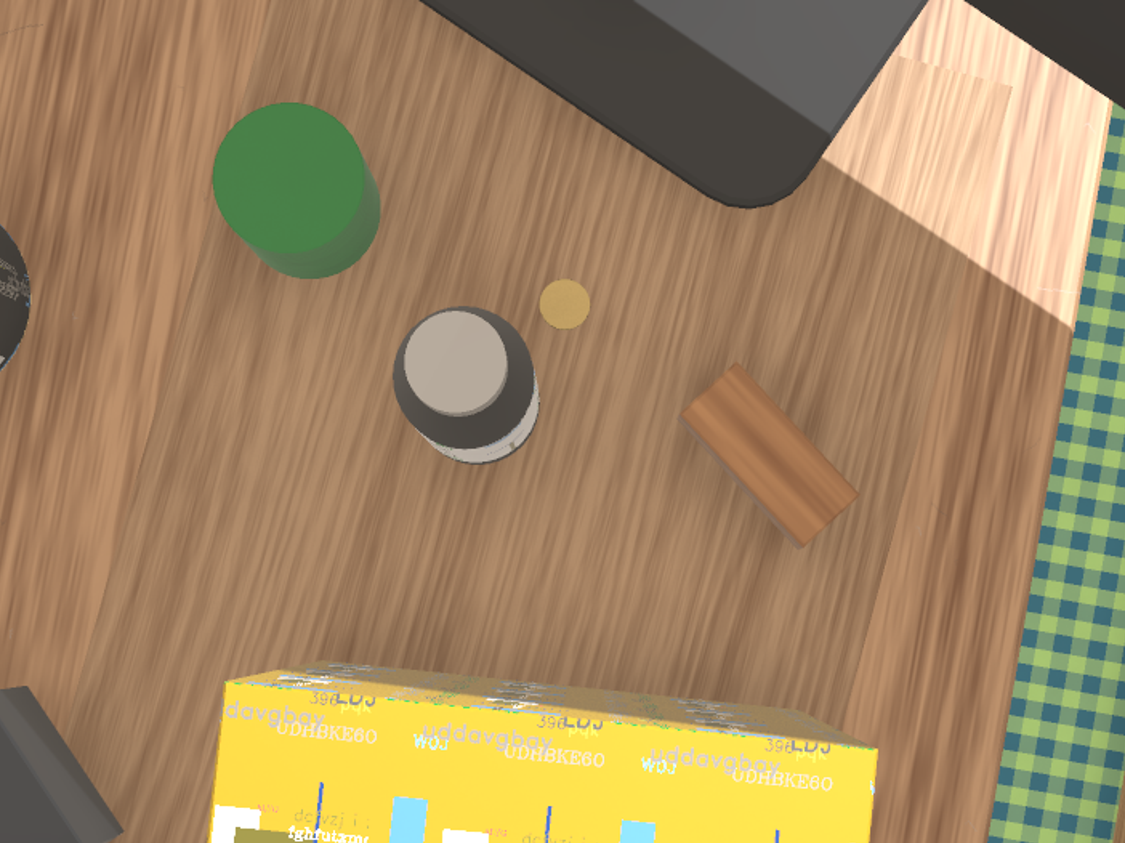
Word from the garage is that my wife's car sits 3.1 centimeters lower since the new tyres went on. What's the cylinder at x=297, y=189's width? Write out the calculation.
Depth: about 71.4 cm
Opposite edges: (229, 225), (362, 158)
Size in the image = sqrt((362 - 229)^2 + (225 - 158)^2) = 149 px
Focal length: about 2170 px
Physical size = depth * size in the image / focal length = 71.4 * 149 / 2170 = 4.9 cm
